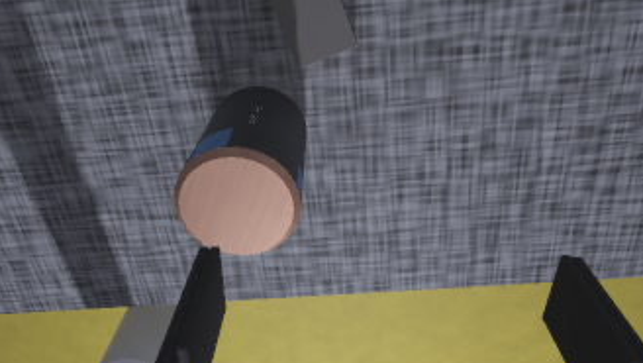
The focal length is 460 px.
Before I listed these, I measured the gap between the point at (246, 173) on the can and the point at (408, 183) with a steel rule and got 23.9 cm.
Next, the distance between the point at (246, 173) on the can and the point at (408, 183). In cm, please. 23.9 cm
